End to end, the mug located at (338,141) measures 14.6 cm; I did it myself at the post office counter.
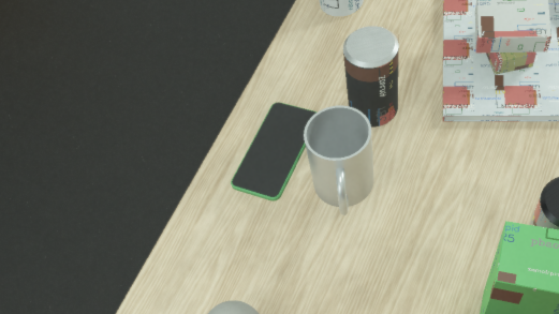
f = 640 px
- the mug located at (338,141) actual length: 14.6 cm.
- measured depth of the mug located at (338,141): 92.4 cm.
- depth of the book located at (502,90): 96 cm.
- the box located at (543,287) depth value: 62.9 cm.
